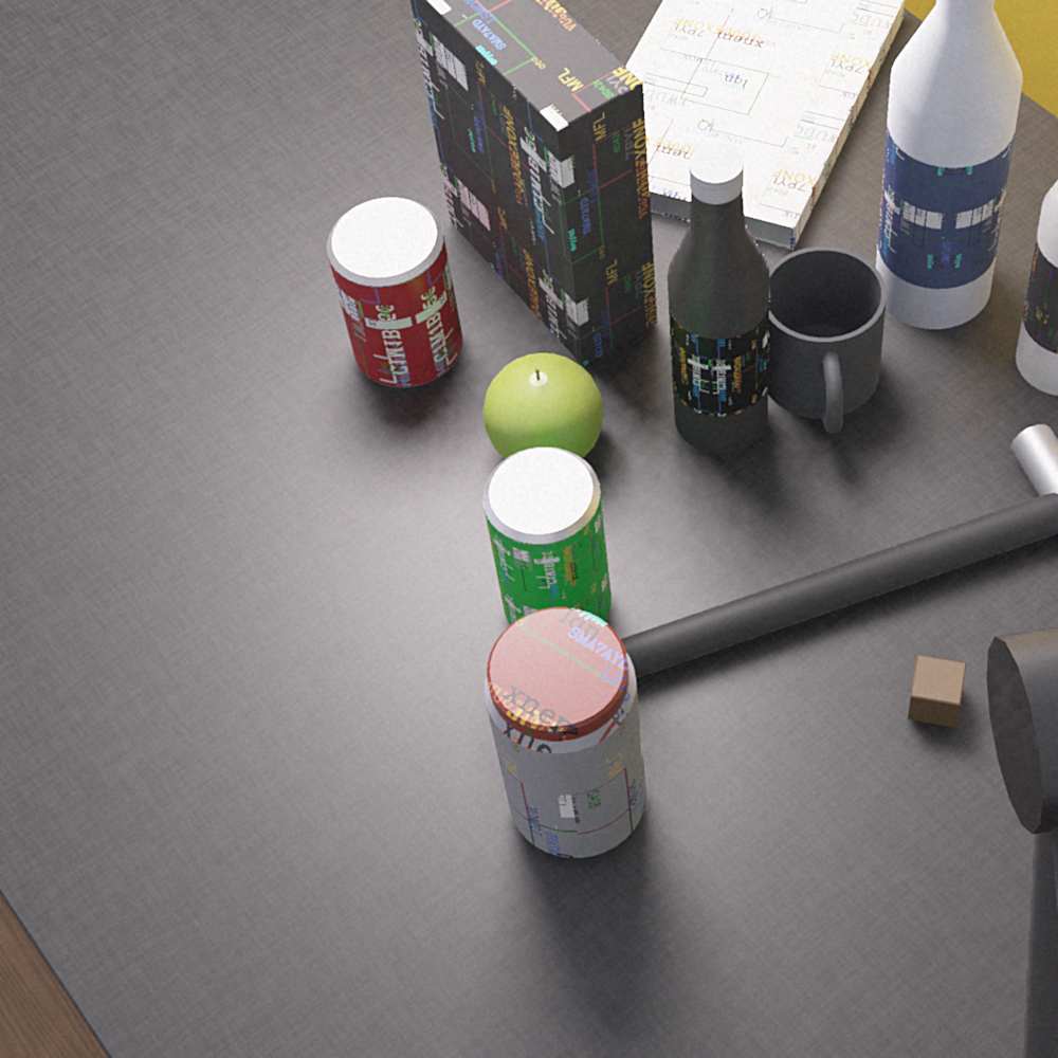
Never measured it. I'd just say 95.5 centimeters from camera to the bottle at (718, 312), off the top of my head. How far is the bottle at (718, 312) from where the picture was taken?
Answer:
In camera coordinates, the bottle at (718, 312) has a depth of 114.9 centimeters.
